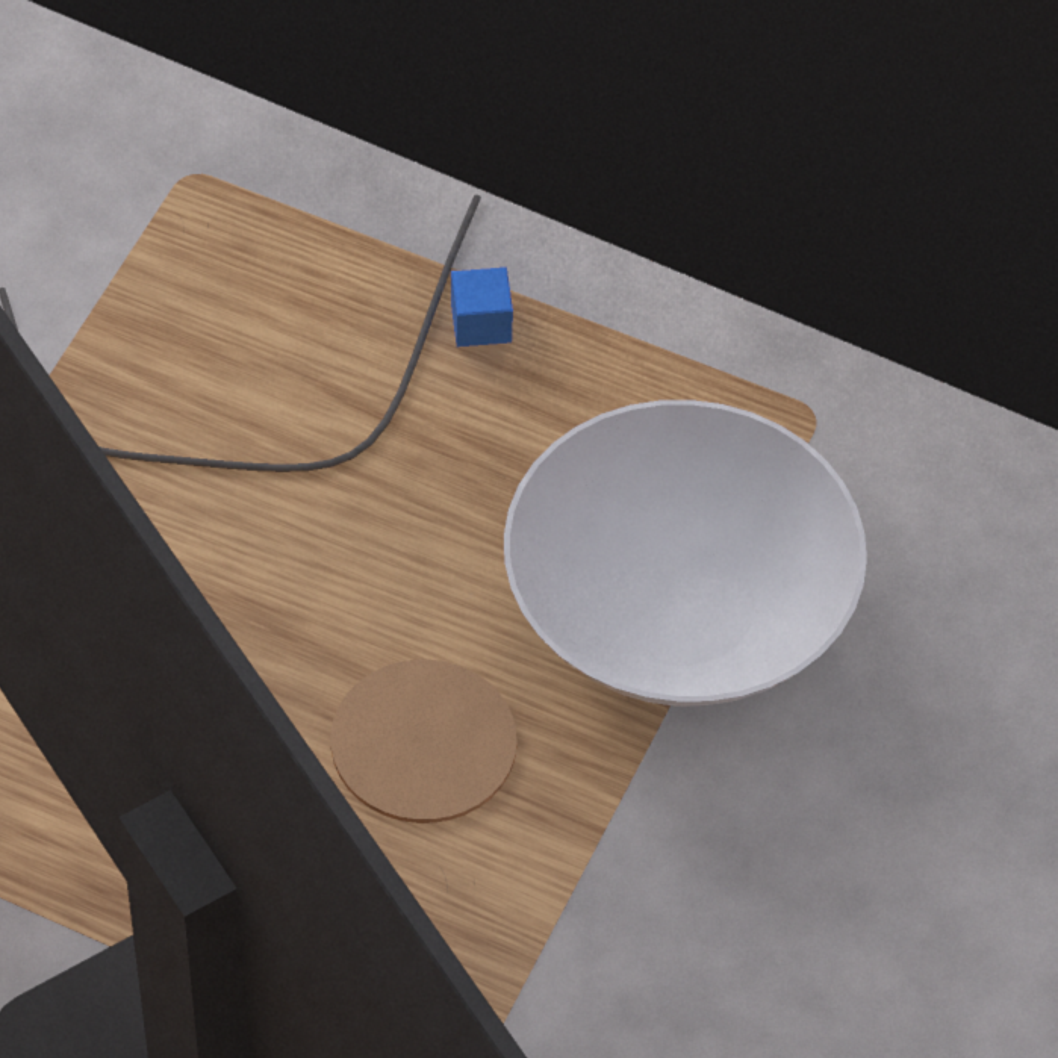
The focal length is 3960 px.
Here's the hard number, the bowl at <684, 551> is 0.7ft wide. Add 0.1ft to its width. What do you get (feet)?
Going by the figure you gave, it's 0.8ft.
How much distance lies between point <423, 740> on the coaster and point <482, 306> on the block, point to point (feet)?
From point <423, 740> on the coaster to point <482, 306> on the block it is 1ft.
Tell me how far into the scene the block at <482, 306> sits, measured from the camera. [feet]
The camera is separated from the block at <482, 306> by 8.2ft.
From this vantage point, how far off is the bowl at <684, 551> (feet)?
The bowl at <684, 551> has a depth from the camera of 7.9ft.
